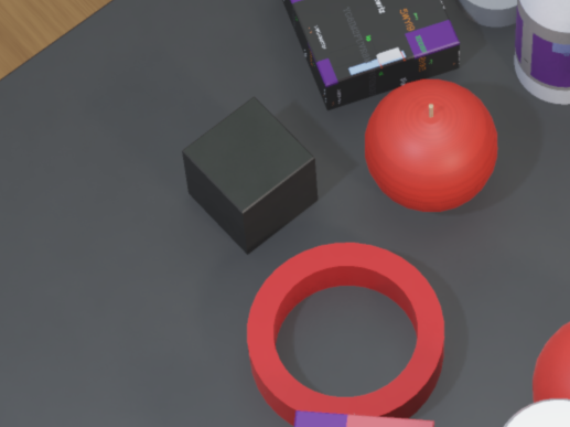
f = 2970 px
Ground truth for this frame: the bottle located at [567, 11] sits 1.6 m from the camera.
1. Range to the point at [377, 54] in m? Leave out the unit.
1.67
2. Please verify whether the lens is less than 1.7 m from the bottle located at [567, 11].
yes
